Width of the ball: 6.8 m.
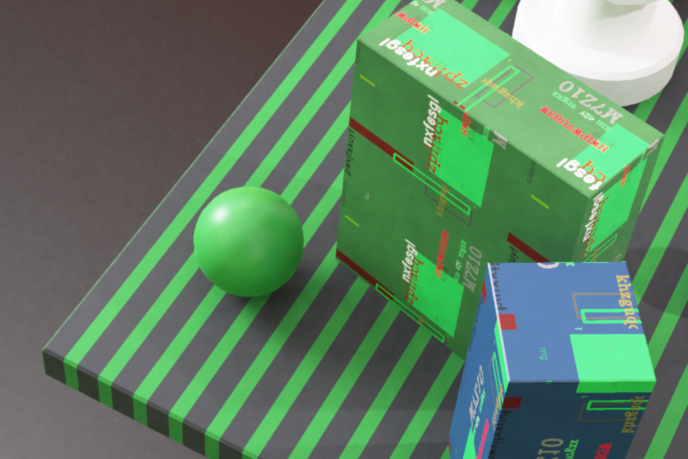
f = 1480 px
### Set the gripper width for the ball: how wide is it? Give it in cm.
Roughly 6.8 cm. The 6.8 m figure must have the wrong number or unit.

